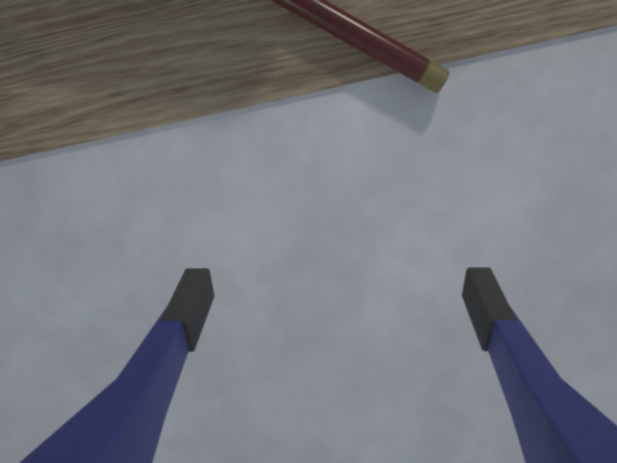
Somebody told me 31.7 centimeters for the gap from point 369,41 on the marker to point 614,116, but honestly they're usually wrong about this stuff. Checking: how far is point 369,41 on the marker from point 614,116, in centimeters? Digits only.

14.1

